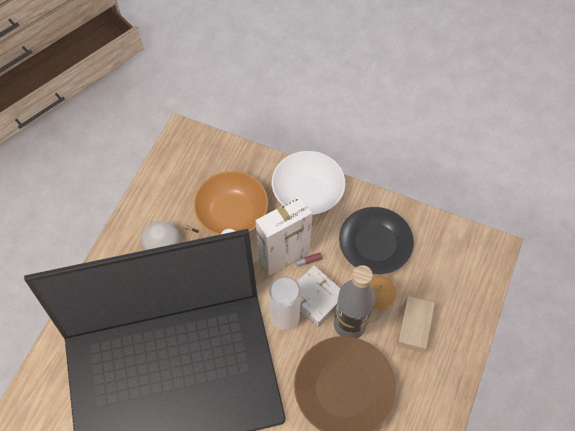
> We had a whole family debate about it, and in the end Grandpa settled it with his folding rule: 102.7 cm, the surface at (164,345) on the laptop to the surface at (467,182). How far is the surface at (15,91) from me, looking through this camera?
174.7 cm
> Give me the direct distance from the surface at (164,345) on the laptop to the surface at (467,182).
102.7 cm
